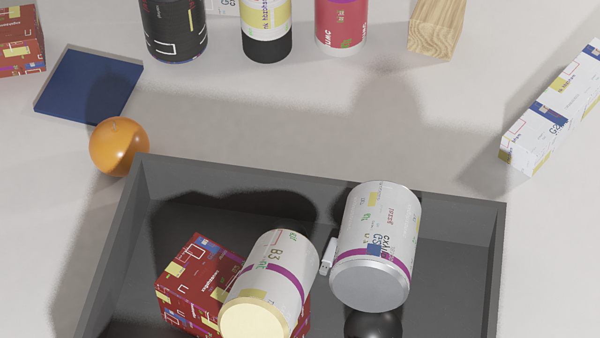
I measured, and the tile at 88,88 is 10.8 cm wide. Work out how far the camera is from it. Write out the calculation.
Real span = 10.8 cm (as stated)
Opposite edges: (50, 79), (128, 98)
Apparent span = sqrt((128 - 50)^2 + (98 - 79)^2) = 80 px
Focal length: about 1080 px
Depth = focal length * real span / apparent span = 1080 * 10.8 / 80 = 145.8 cm
